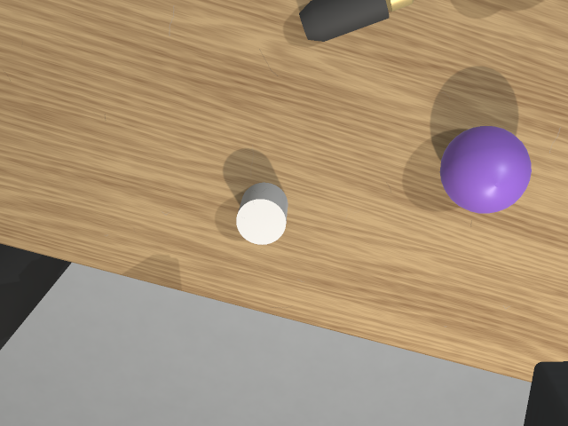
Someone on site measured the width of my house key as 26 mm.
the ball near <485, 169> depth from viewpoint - 268 mm
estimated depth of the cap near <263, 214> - 299 mm
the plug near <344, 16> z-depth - 266 mm
